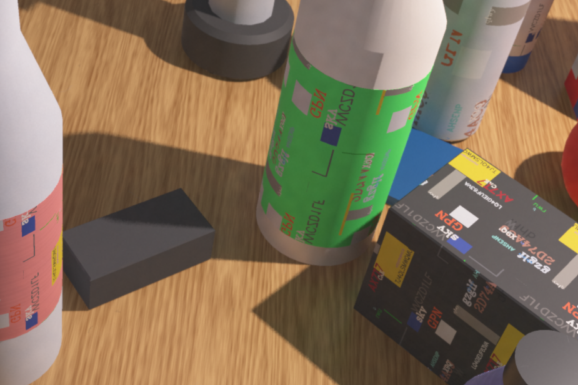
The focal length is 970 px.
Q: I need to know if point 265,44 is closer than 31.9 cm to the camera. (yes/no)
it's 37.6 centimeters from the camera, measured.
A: No
